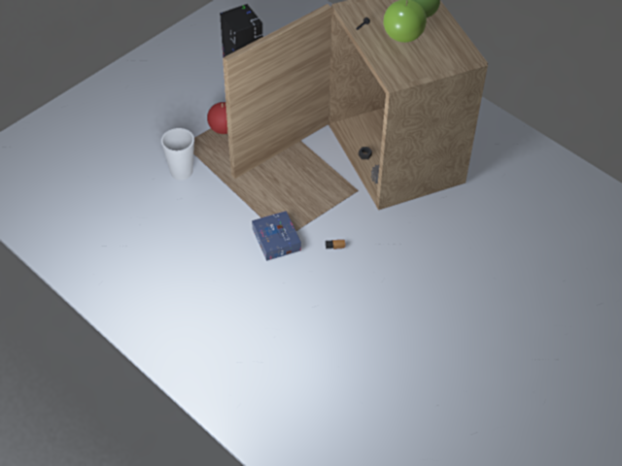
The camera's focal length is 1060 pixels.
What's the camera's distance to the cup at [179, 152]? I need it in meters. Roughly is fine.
2.2
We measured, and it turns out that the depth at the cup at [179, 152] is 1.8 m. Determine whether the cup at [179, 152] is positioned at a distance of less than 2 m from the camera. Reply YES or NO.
YES.
